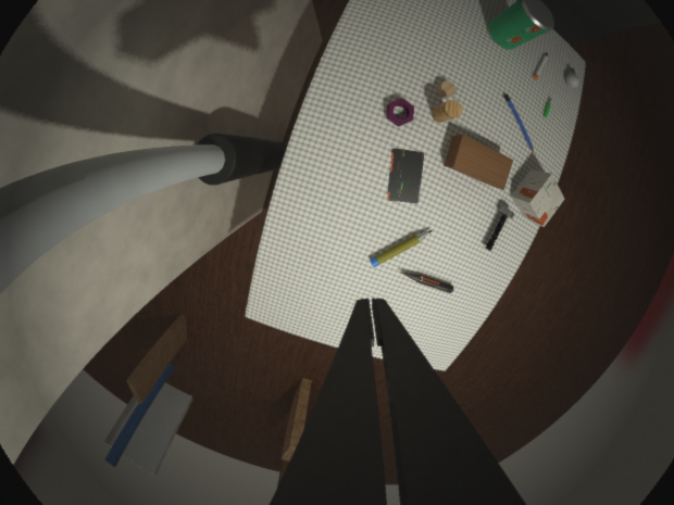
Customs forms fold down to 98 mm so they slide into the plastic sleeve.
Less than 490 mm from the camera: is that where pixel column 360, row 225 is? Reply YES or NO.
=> YES.
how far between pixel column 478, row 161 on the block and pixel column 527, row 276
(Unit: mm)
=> 1375 mm.
